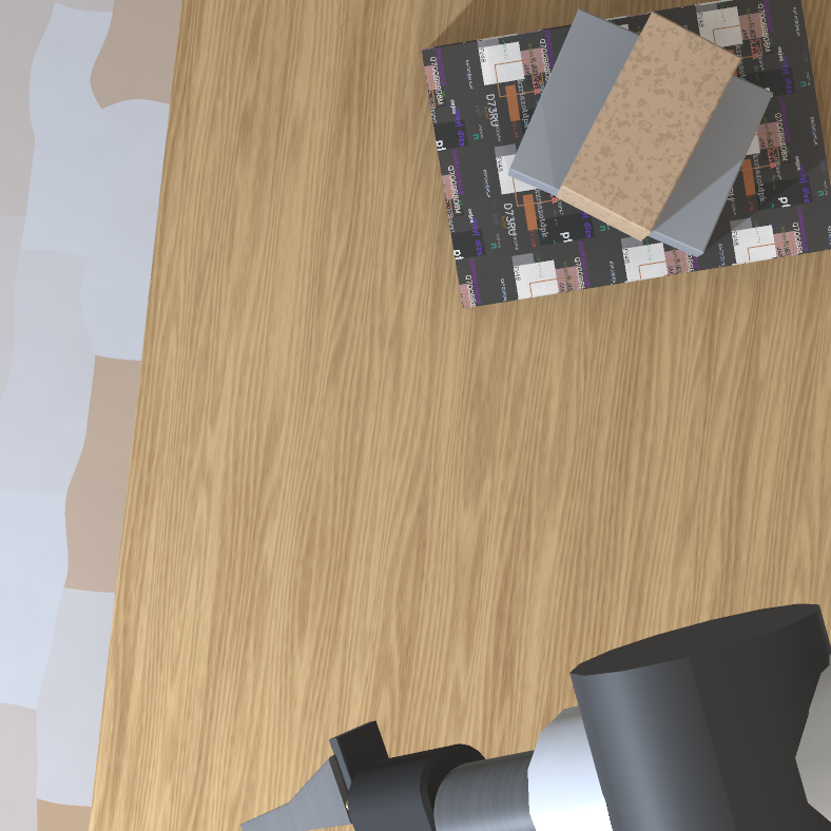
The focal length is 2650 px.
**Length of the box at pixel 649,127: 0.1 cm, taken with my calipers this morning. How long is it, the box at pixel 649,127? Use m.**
That 0.1 cm doesn't fit this picture. I'd estimate 0.1 meters.

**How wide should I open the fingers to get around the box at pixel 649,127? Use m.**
0.05 meters

